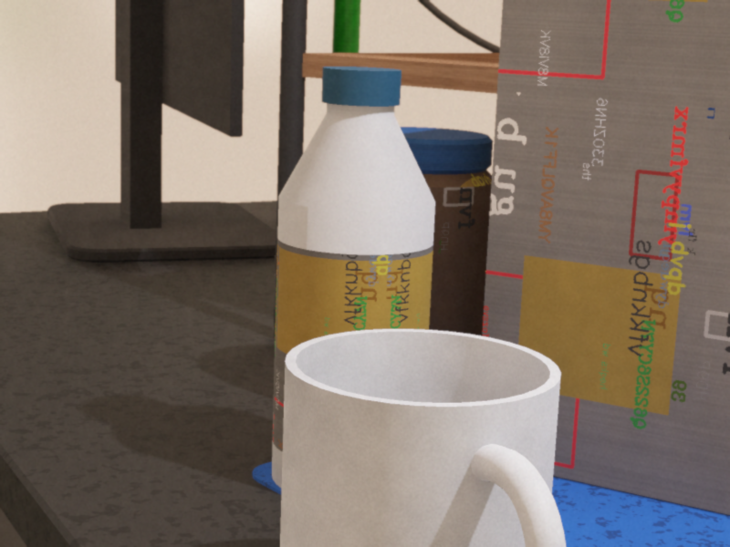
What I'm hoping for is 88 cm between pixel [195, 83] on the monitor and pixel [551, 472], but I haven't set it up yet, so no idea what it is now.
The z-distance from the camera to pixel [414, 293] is 47.1 cm.
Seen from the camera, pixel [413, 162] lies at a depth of 47.4 cm.
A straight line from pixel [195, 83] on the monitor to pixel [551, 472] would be 55.5 cm long.
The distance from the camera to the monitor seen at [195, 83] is 85.3 cm.
